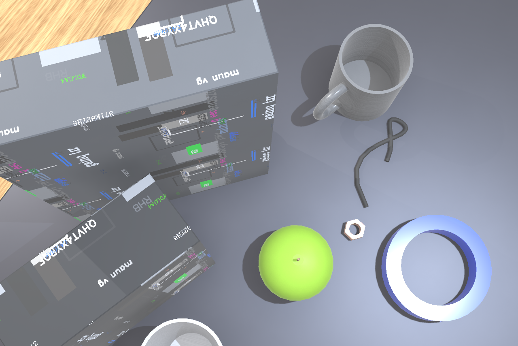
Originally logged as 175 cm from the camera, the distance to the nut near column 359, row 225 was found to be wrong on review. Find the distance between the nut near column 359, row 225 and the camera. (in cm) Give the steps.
Actual span: about 2.2 cm
Edges: (346, 222), (362, 236)
Span in pixels = sqrt((362 - 346)^2 + (236 - 222)^2) = 21 px
Focal length: about 650 px
Distance = focal length * actual span / span in pixels = 650 * 2.2 / 21 = 68.1 cm
